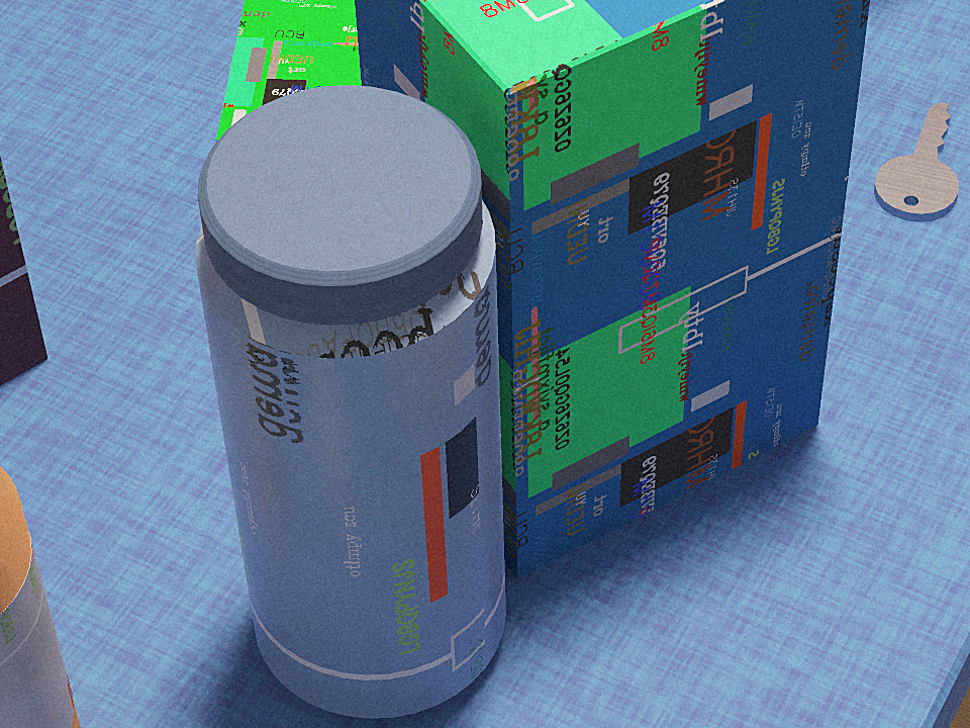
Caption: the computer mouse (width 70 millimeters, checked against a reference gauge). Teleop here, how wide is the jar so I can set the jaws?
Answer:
About 59 millimeters.
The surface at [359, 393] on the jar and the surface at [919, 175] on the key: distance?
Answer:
About 259 millimeters apart.
